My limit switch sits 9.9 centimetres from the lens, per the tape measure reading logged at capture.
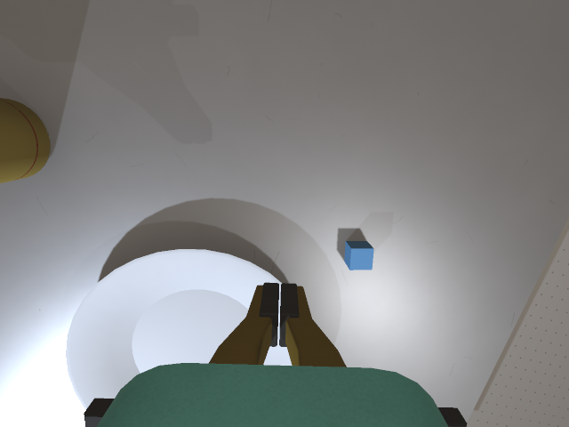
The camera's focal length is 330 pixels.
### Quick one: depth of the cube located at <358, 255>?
24.9 centimetres

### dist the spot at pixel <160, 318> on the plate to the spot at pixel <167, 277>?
4 centimetres

